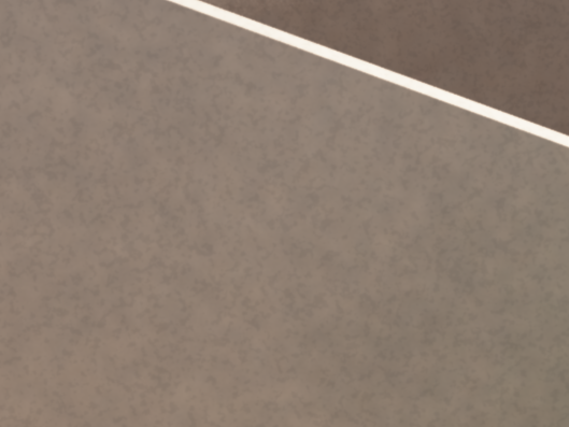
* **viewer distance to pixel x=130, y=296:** 73 centimeters
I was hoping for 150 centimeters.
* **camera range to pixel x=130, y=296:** 73 centimeters
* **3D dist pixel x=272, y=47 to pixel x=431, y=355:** 7 centimeters
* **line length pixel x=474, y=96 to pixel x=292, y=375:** 26 centimeters
